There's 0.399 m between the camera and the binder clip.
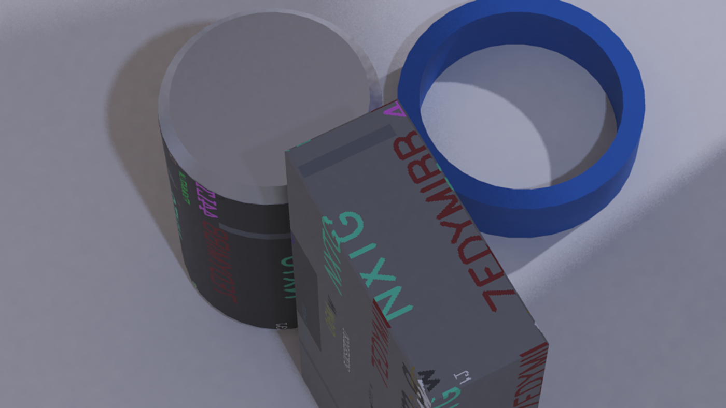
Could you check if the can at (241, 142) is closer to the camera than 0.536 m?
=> no
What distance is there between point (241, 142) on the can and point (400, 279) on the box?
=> 0.113 m
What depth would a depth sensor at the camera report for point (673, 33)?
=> Estimated at 0.873 m.
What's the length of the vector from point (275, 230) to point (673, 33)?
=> Looks like 0.215 m.
